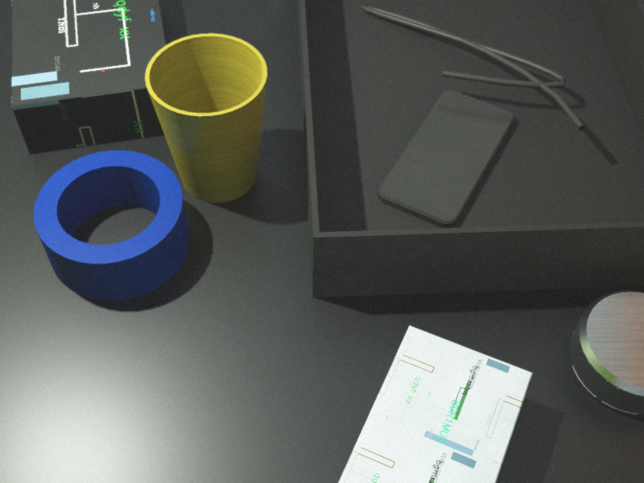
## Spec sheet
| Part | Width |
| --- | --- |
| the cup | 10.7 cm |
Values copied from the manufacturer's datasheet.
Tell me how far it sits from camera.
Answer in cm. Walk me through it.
True size = 10.7 cm (your figure)
Endpoints: (164, 135), (264, 97)
Size in the image = √((264 − 164)² + (135 − 97)²) = 107 px
Focal length ≈ 840 px
Distance = focal length × true size / size in the image = 840 × 10.7 / 107 = 84.0 cm
